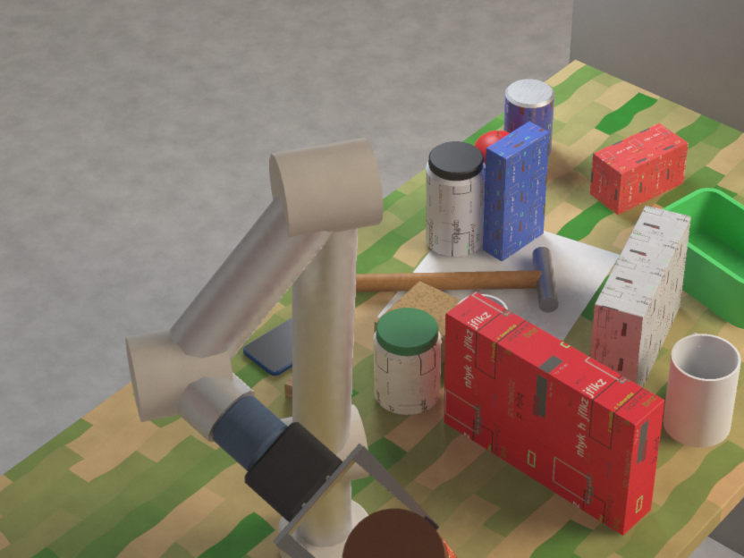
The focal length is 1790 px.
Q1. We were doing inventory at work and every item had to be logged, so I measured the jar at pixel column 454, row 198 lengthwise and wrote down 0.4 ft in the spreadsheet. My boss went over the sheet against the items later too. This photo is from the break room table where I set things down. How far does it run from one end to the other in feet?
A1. 0.4 ft

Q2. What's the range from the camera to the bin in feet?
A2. 6.2 ft

